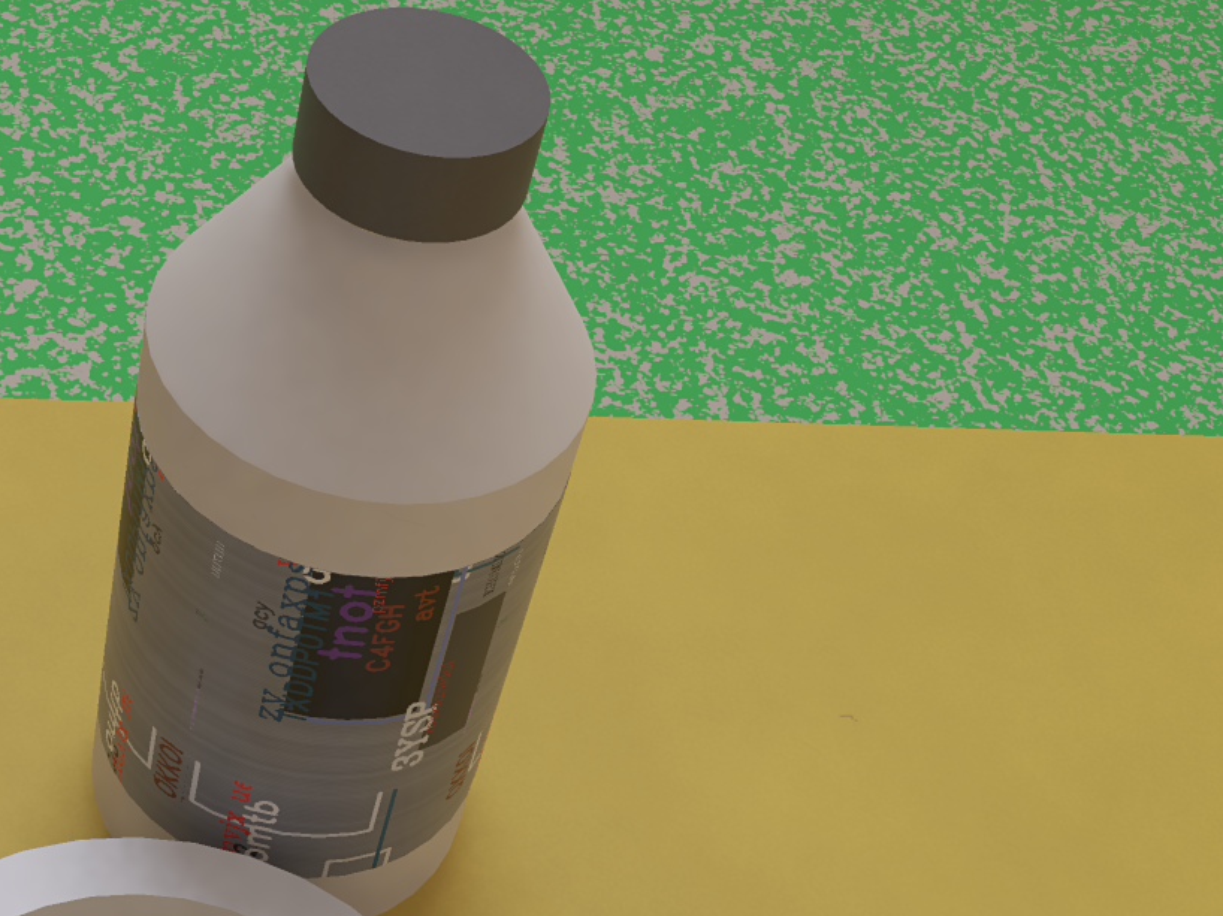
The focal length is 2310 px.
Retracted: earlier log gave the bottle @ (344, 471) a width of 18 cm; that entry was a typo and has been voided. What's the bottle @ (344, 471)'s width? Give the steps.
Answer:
Distance from the camera: about 30.5 cm
Opposite edges: (138, 380), (558, 513)
Size in the image = sqrt((558 - 138)^2 + (513 - 380)^2) = 441 px
True size = distance from the camera * size in the image / focal length = 30.5 * 441 / 2310 = 5.8 cm
